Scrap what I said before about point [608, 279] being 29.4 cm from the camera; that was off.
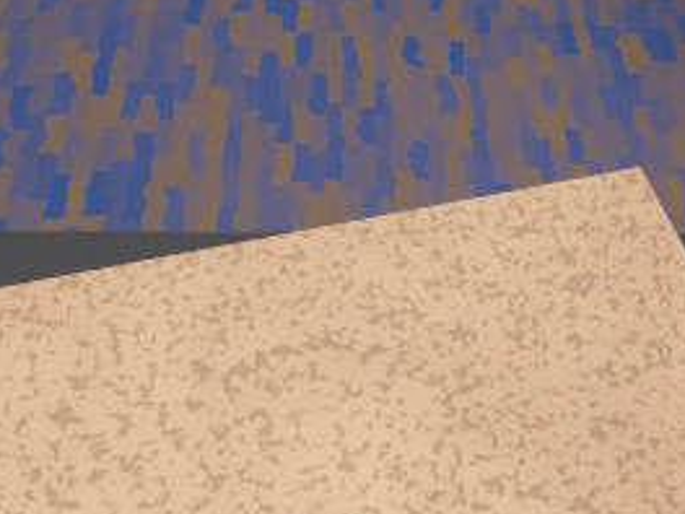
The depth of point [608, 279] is 26.3 cm.
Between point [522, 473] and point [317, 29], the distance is 152.9 cm.
